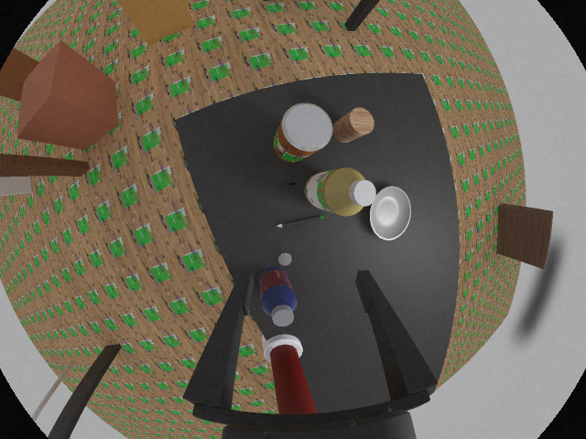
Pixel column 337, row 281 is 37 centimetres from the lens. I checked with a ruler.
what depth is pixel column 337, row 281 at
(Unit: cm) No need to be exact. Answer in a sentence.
The camera is 37 centimetres from pixel column 337, row 281.
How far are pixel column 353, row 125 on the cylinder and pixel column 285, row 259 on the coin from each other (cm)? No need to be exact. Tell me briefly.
24 centimetres
